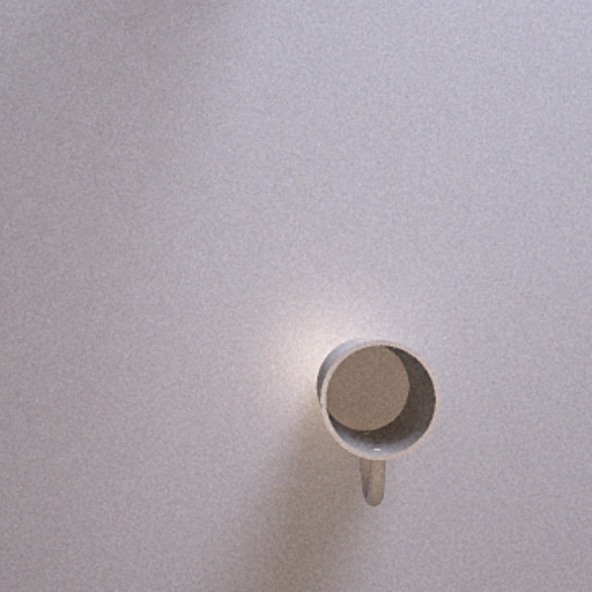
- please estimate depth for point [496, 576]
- 54.3 cm
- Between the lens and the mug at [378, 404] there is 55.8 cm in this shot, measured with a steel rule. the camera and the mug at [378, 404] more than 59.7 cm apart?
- No
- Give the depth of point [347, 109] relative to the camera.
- 57.2 cm
